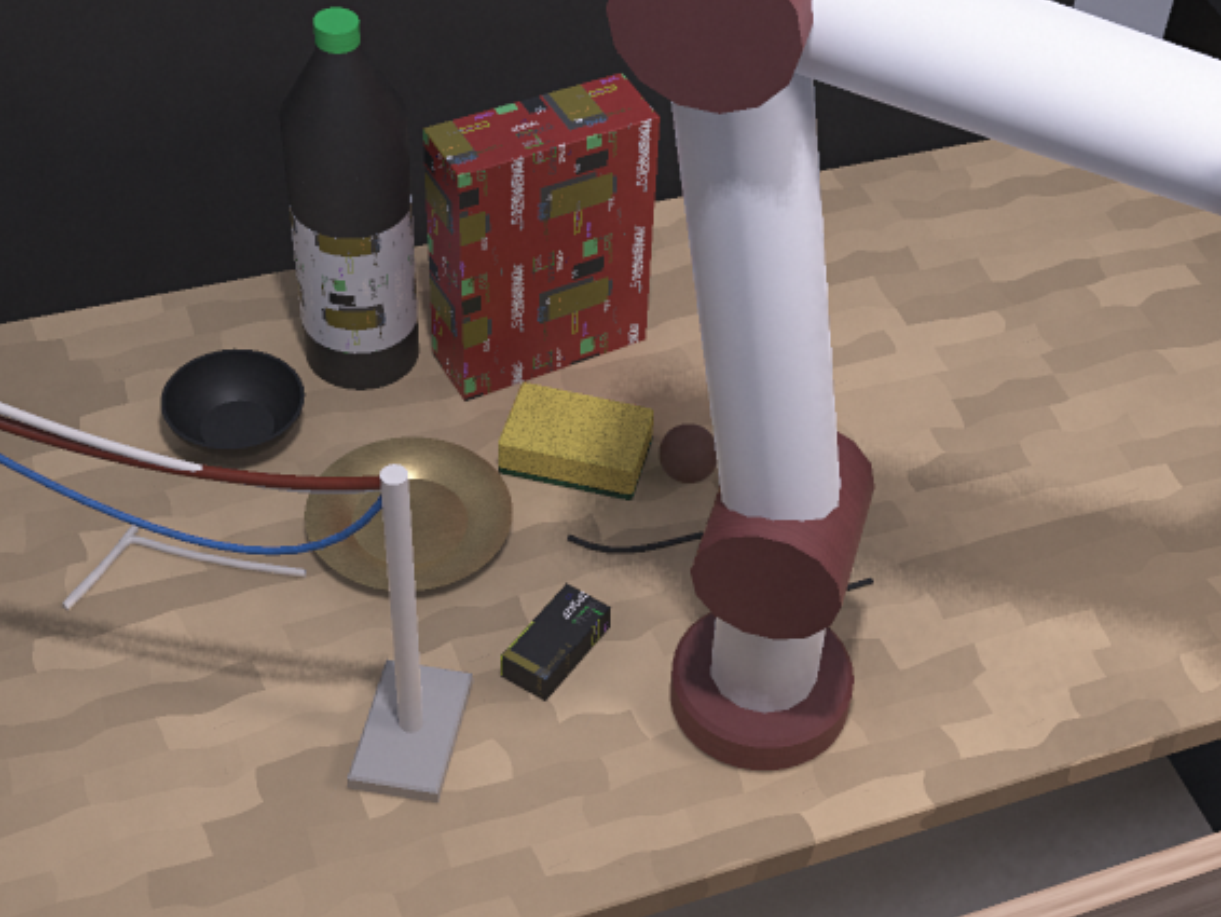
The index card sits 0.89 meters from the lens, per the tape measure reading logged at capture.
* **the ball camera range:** 1.53 meters
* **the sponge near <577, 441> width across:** 0.07 meters
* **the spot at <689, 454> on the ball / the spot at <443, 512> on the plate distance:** 0.19 meters
